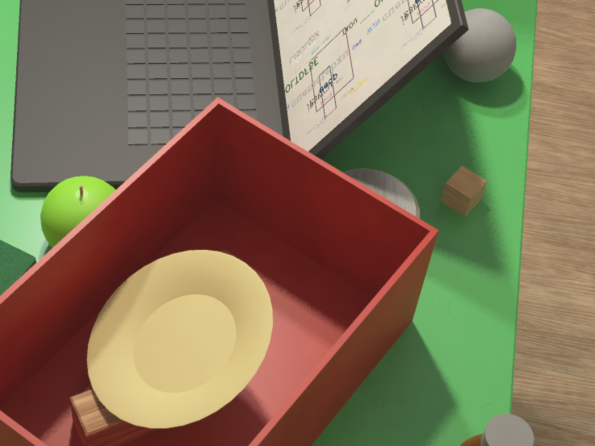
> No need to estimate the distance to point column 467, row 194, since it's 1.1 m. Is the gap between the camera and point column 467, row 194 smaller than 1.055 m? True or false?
false
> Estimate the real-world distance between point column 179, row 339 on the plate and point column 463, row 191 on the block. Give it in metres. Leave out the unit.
0.308
